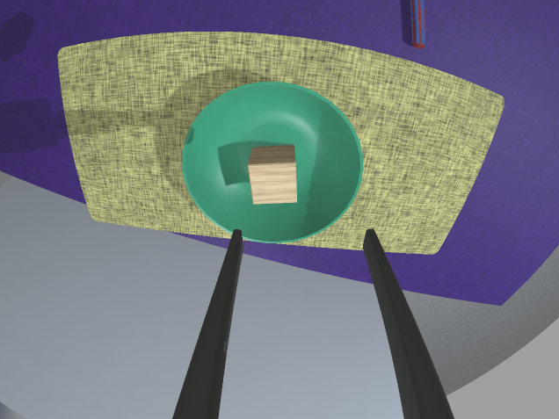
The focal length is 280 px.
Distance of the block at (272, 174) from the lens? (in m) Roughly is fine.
0.26 meters.
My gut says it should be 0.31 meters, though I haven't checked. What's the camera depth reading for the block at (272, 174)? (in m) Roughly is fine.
0.26 meters.
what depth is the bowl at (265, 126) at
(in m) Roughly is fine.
0.28 meters.
